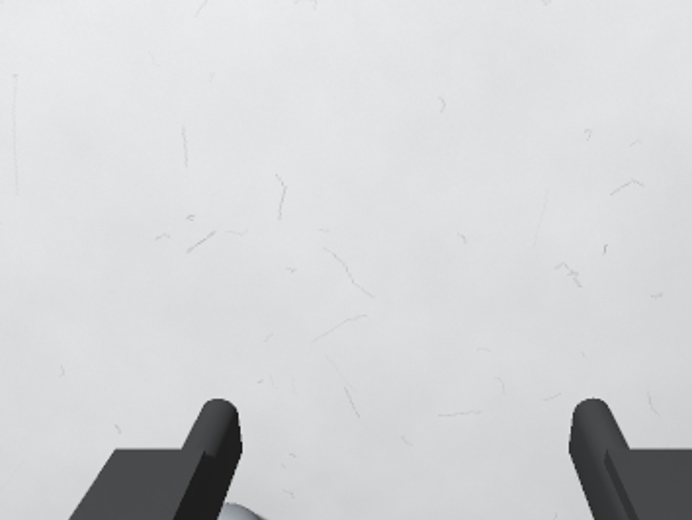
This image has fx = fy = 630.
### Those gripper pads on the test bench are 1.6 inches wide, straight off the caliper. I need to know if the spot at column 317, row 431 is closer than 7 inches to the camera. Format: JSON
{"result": false}

